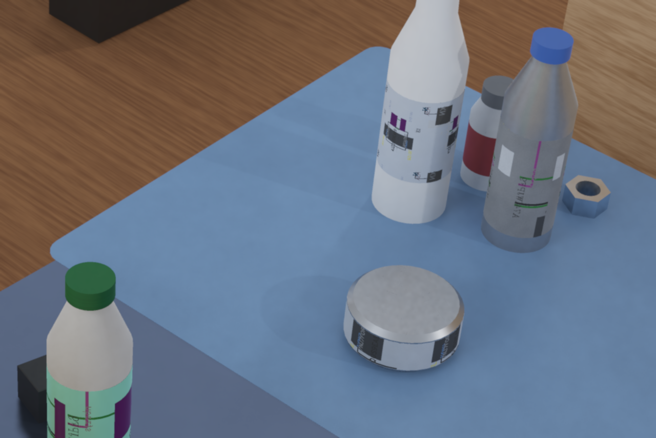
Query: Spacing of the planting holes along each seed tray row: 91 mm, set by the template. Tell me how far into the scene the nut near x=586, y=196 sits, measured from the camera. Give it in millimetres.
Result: 1424 mm.
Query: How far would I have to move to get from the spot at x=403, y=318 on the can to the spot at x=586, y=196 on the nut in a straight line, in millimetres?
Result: 243 mm.
